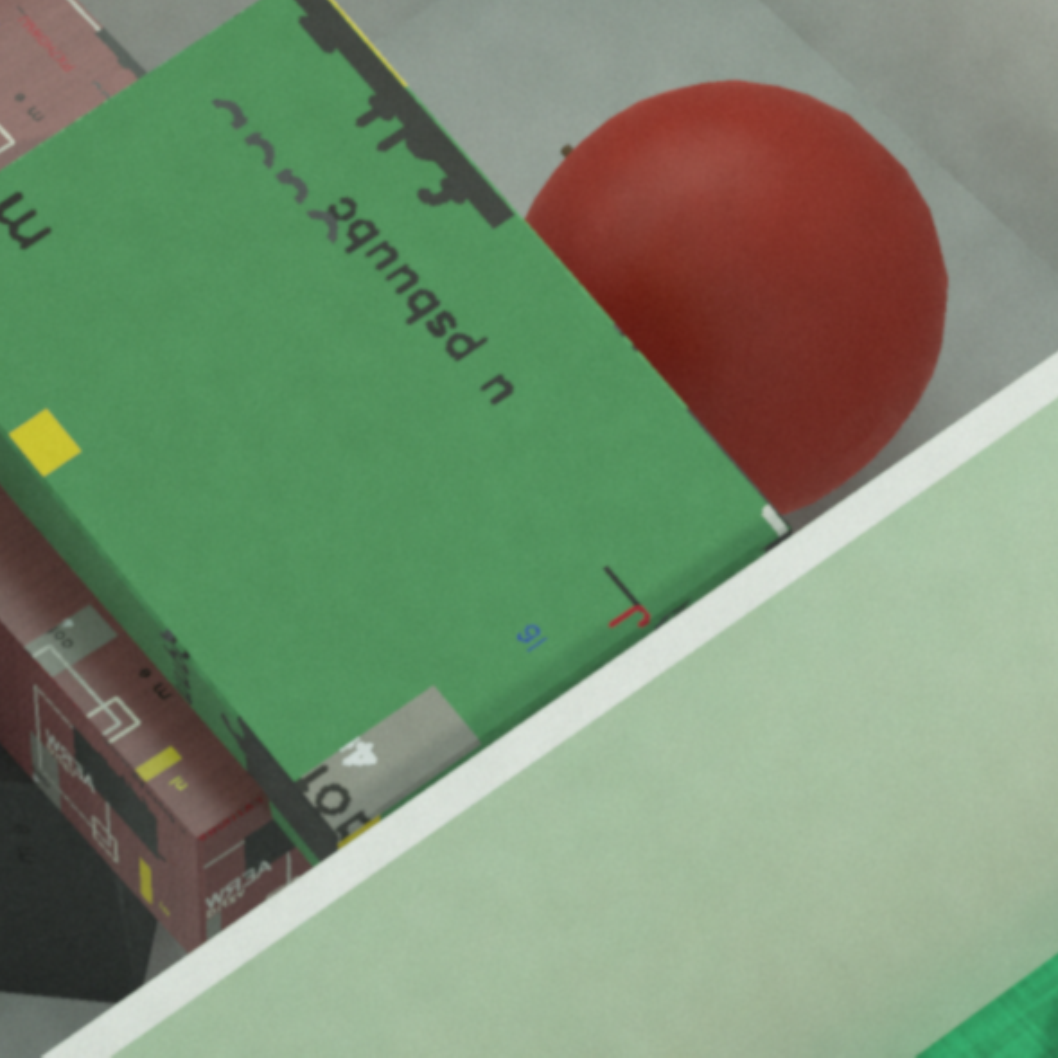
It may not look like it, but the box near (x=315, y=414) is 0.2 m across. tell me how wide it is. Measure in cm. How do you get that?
True size = 20.0 cm (your figure)
So the width is 20.0 cm.
